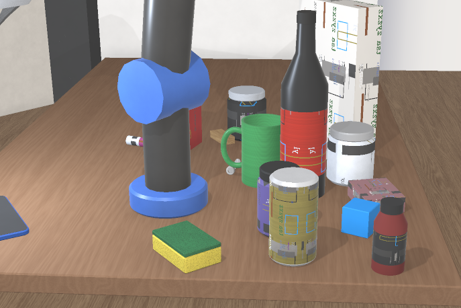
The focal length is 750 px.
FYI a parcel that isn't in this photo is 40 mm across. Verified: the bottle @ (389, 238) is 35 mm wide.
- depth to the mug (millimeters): 1046
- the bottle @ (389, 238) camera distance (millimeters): 811
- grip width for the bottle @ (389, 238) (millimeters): 35
